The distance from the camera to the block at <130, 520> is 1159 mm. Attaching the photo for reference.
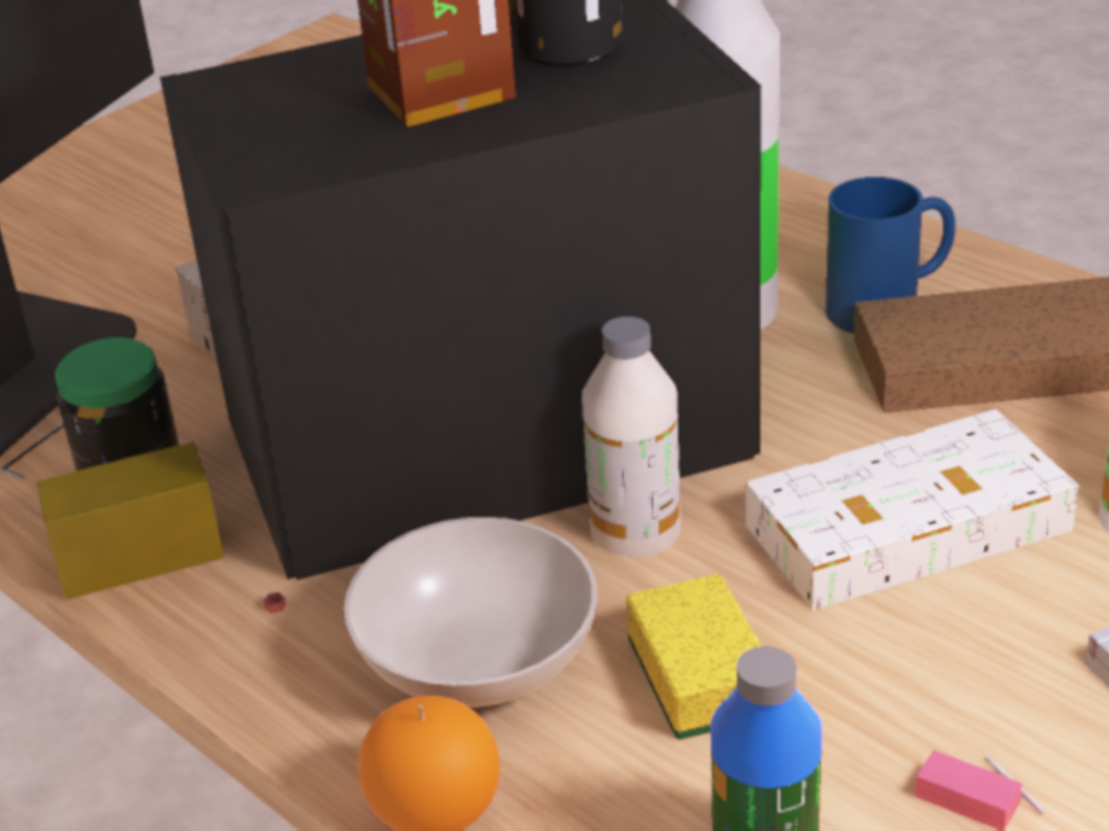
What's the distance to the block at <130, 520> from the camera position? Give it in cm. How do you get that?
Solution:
Depth = 115.9 cm (given)
There's nothing to calculate: the depth is 115.9 cm.
